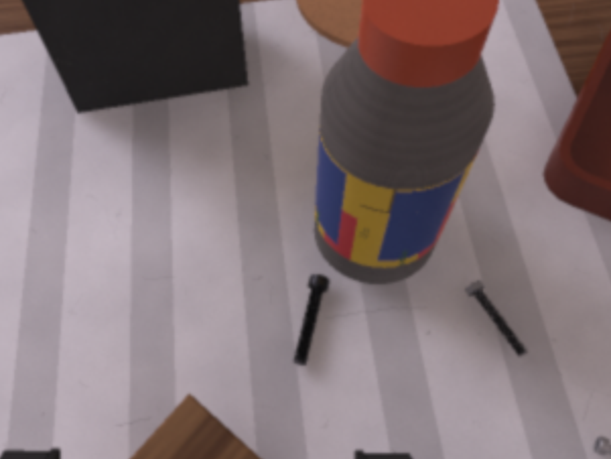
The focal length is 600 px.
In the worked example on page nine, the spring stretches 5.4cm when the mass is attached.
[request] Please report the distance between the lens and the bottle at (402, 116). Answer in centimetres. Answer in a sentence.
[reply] I'd say 15.5 centimetres.
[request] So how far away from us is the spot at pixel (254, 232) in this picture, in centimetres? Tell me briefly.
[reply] Maybe 23.9 centimetres.
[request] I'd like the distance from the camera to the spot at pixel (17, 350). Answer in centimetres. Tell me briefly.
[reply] About 21.3 centimetres.
